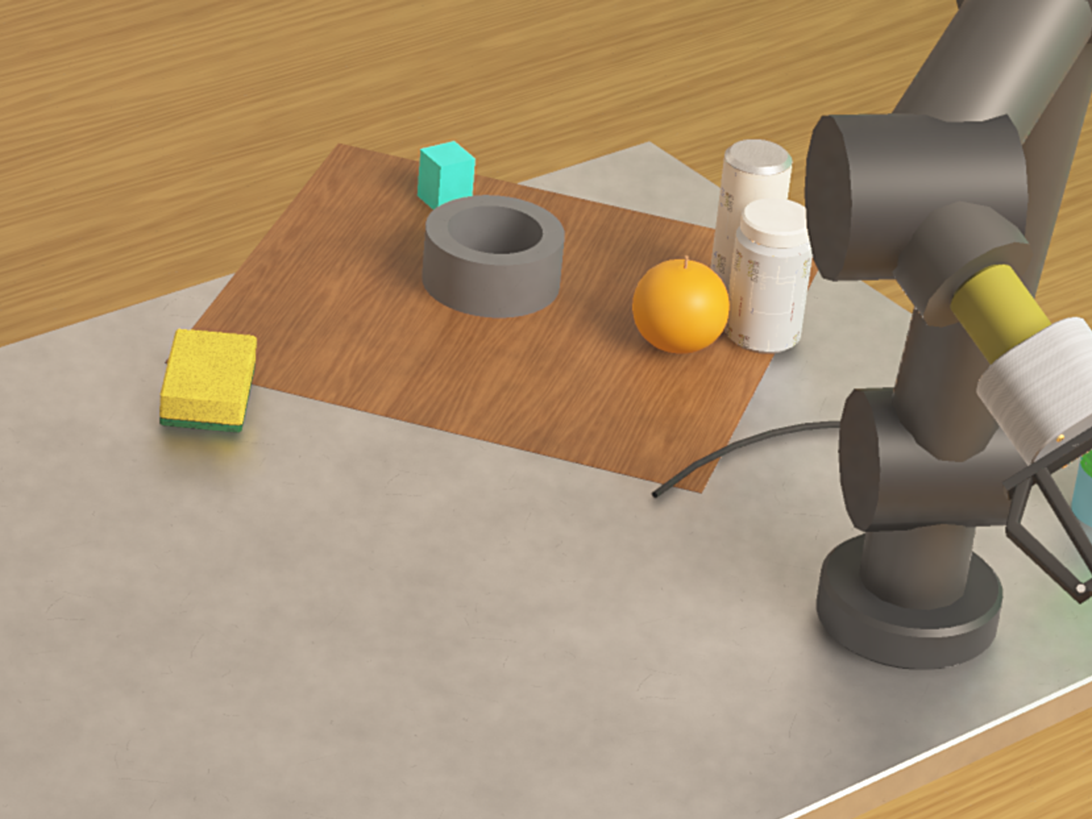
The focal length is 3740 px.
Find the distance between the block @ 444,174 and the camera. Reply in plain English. In camera coordinates, the block @ 444,174 has a depth of 3.05 m.
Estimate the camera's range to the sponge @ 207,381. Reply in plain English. The distance from the camera to the sponge @ 207,381 is 2.78 m.
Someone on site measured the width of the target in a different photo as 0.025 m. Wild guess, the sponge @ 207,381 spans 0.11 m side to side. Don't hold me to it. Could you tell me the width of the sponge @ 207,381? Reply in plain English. Measured across, the sponge @ 207,381 comes to 0.06 m.
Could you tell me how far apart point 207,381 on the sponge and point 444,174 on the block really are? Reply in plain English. The distance from point 207,381 on the sponge to point 444,174 on the block is 0.37 m.
